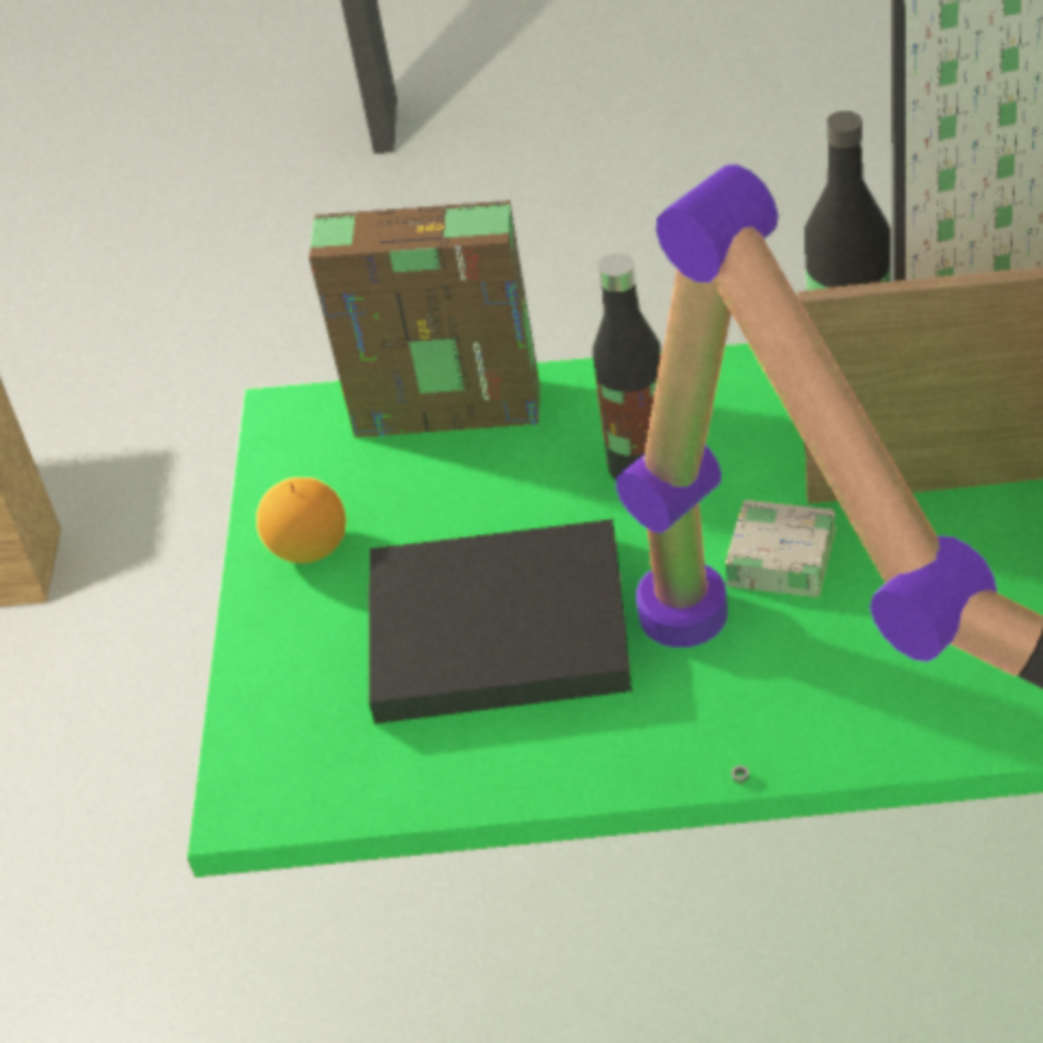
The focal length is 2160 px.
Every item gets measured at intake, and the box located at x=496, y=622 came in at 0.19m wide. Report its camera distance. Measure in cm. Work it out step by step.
Real span = 19.0 cm (your figure)
Endpoints: (371, 636), (623, 605)
Span in pixels = √((623 − 371)² + (636 − 605)²) = 254 px
Depth = focal length × real span ÷ span in pixels = 2160 × 19.0 ÷ 254 = 161.6 cm
